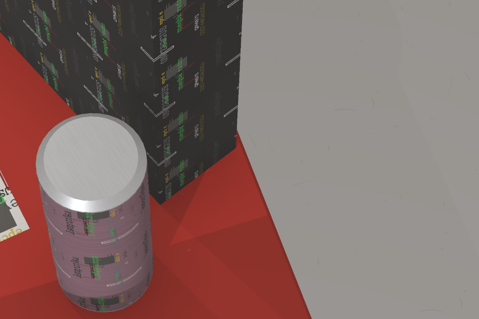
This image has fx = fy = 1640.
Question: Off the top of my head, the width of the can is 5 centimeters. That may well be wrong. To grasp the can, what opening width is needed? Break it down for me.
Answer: Depth ≈ 80.2 cm
Edge pixels: (45, 216), (149, 209)
Size in pixels = sqrt((149 - 45)^2 + (216 - 209)^2) = 104 px
Actual size = depth * size in pixels / focal length = 80.2 * 104 / 1640 = 5.1 cm
